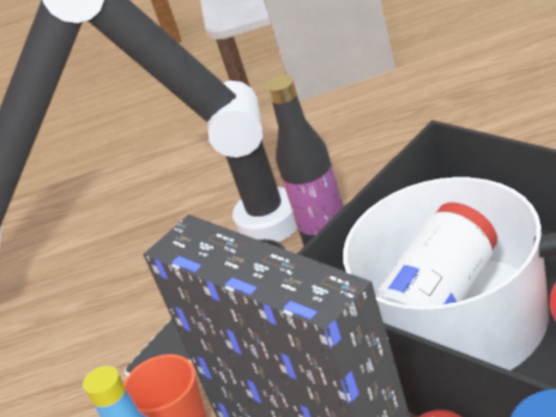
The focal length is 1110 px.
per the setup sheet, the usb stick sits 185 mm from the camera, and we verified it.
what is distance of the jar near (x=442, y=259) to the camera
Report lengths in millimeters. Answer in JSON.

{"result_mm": 1094}

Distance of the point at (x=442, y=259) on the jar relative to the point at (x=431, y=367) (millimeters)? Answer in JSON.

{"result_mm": 122}

